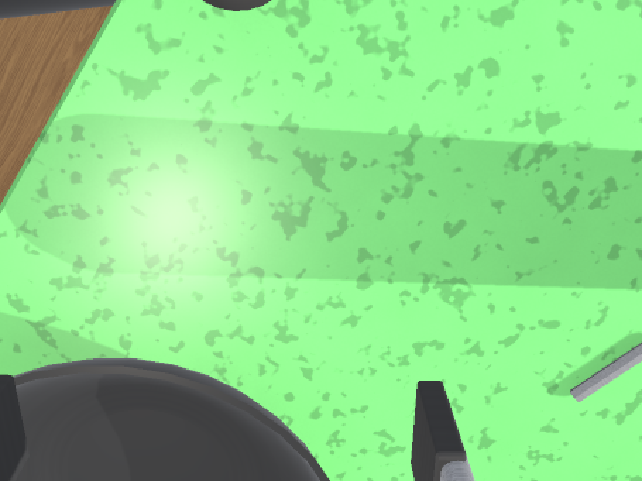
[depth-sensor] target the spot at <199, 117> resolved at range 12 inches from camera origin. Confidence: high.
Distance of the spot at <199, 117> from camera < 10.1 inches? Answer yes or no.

No.

